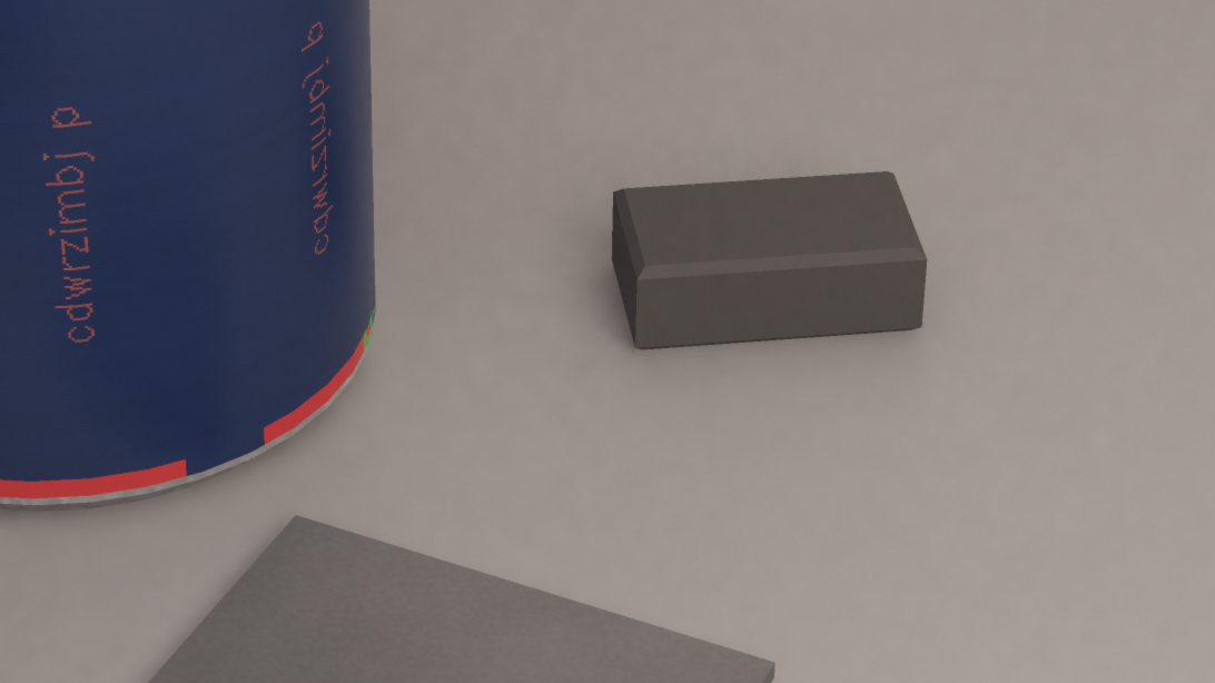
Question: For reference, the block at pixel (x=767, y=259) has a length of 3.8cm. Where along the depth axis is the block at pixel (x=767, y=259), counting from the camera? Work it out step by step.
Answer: Real size = 3.8 cm (as stated)
Edges: (615, 270), (922, 249)
Size in pixels = √((922 − 615)² + (270 − 249)²) = 308 px
Focal length ≈ 3760 px
Depth = focal length × real size ÷ size in pixels = 3760 × 3.8 ÷ 308 = 46.4 cm
